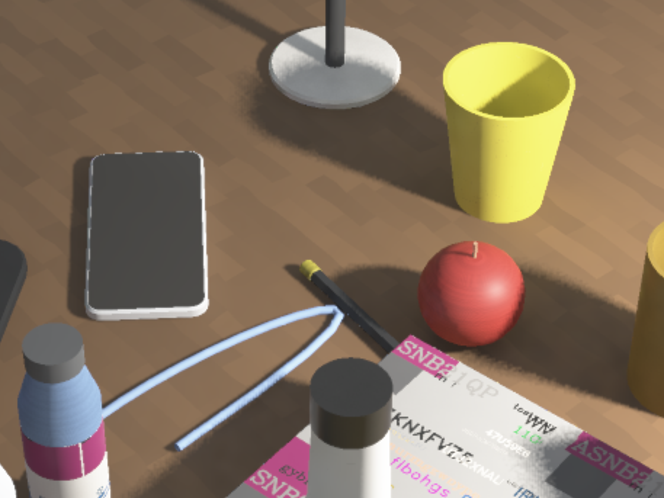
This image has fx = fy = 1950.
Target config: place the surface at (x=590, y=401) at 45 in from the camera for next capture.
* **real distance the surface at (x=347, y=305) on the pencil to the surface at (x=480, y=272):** 4 in.
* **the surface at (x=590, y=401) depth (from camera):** 44 in.
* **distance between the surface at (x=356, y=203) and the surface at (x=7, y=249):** 9 in.
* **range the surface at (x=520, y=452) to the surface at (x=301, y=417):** 6 in.
